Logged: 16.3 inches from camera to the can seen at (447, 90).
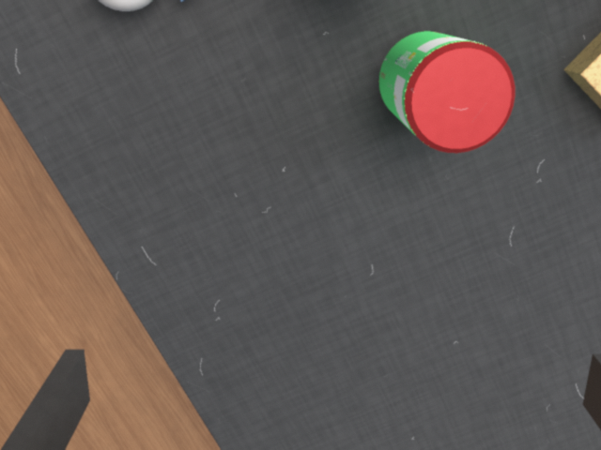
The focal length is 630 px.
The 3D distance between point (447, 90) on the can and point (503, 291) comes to 9.9 inches.
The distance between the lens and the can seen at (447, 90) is 16.3 inches.
